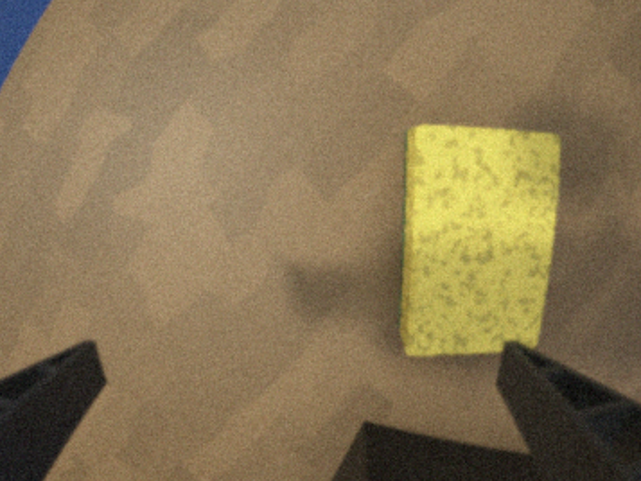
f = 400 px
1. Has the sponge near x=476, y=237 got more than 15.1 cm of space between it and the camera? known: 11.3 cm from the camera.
no
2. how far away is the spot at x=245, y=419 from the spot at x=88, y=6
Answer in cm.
~18.4 cm
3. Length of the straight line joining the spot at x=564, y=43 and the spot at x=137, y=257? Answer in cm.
~18.2 cm
